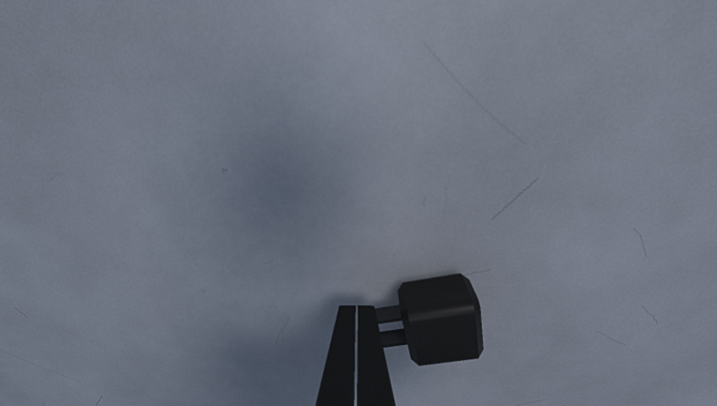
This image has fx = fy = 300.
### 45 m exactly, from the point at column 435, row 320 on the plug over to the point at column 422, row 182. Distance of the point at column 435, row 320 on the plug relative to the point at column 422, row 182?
I think there's been a mix-up: it looks like 45 millimeters, not 45 m.

